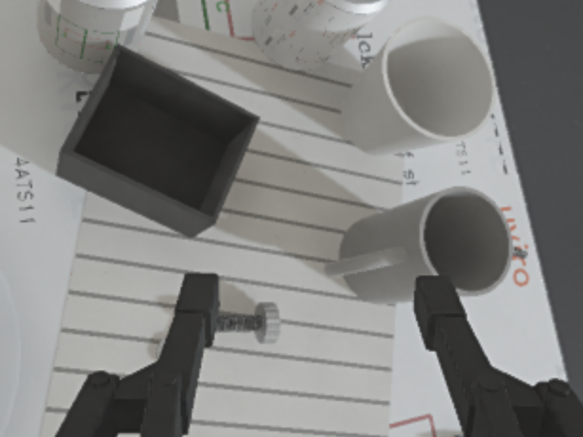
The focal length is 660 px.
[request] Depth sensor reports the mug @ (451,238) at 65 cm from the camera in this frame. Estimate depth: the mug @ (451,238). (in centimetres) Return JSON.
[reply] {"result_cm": 65}
